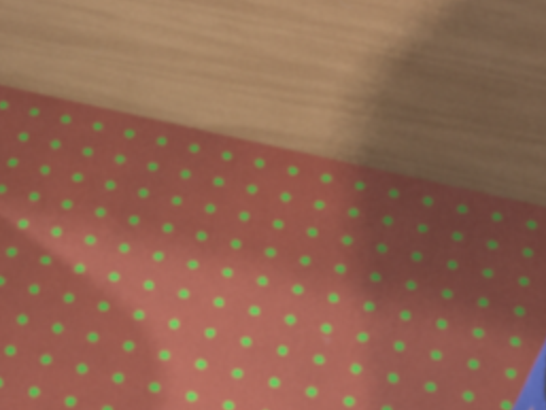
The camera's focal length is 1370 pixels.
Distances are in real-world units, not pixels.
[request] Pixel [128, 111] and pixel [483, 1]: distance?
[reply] 12.9 cm
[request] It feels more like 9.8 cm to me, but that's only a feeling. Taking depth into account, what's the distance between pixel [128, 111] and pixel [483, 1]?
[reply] 12.9 cm
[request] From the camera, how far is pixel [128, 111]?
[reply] 44.8 cm
